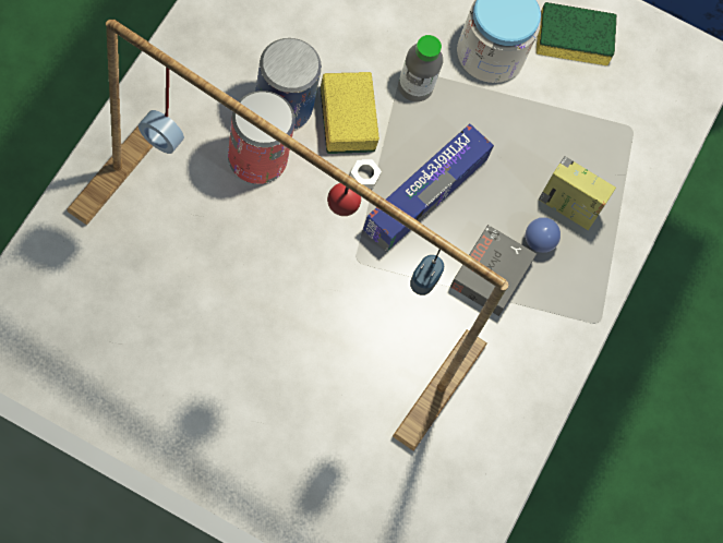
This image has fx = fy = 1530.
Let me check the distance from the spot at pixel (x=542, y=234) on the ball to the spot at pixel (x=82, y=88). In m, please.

1.11 m.

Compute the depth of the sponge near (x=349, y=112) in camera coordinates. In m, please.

1.88 m.

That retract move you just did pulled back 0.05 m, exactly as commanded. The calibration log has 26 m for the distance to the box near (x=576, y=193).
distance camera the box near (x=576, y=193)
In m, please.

About 1.84 m, going by the photo. Is 26 m a typo?

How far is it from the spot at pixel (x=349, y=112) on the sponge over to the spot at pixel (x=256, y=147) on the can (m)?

0.16 m.

